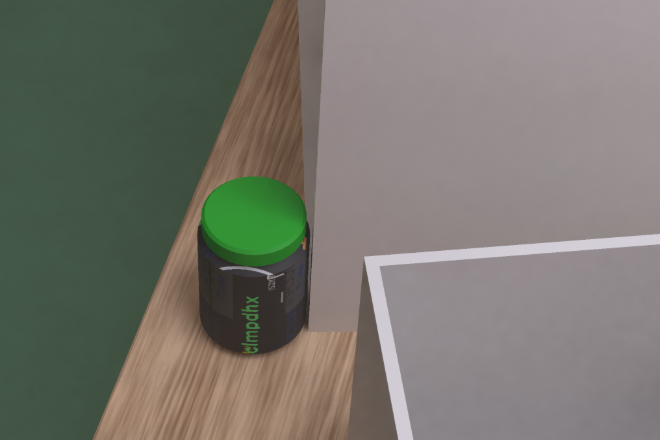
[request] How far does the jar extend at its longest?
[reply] 12 cm
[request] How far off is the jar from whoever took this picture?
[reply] 96.6 cm
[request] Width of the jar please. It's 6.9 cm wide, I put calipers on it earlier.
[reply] 6.9 cm
